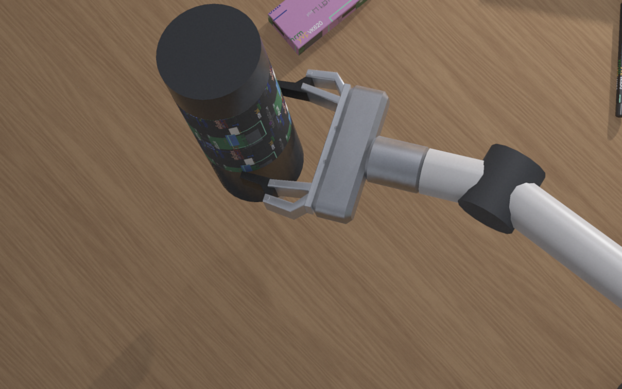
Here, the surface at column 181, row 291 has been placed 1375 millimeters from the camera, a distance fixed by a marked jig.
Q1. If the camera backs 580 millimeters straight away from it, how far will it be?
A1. It works out to 1955 millimeters.

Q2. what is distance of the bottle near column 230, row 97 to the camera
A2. The bottle near column 230, row 97 has a depth from the camera of 1043 millimeters.

